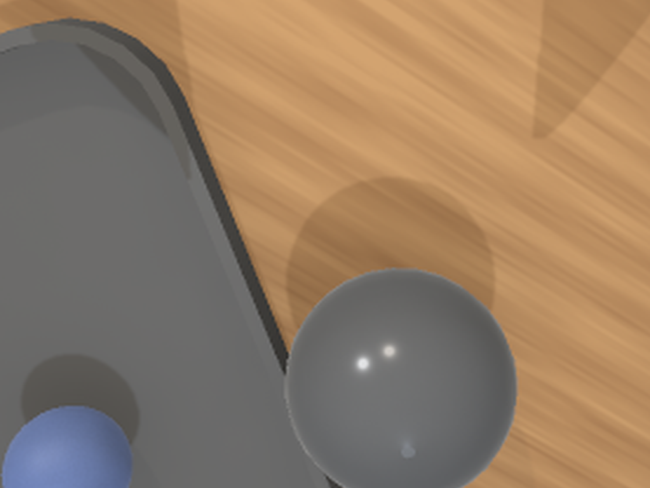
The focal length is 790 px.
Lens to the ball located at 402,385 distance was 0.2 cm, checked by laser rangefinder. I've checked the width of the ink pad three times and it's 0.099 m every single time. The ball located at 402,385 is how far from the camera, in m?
About 0.2 m, going by the photo. Is 0.2 cm a typo?
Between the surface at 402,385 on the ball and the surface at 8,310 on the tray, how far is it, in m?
About 0.14 m.
